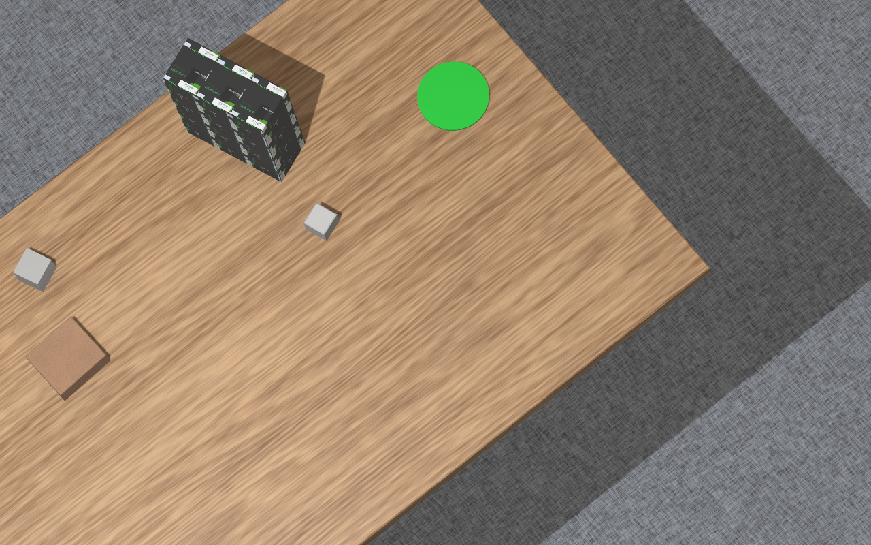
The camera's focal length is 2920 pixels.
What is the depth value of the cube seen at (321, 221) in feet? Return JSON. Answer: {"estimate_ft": 12.6}
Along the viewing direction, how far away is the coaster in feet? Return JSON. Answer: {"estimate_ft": 12.8}
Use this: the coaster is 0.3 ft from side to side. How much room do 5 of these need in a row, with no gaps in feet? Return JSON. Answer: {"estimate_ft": 1.5}
